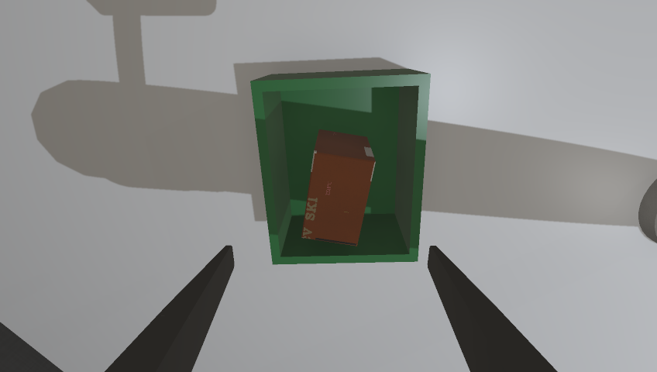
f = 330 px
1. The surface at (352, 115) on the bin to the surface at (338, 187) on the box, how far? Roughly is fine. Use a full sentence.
As the crow flies, the surface at (352, 115) on the bin to the surface at (338, 187) on the box is 0.08 m.
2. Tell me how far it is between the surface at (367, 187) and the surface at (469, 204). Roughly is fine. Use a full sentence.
Going straight from the surface at (367, 187) to the surface at (469, 204) covers 0.13 m.
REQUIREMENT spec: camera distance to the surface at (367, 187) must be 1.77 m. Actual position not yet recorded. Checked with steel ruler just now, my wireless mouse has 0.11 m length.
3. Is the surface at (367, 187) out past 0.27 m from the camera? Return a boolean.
false
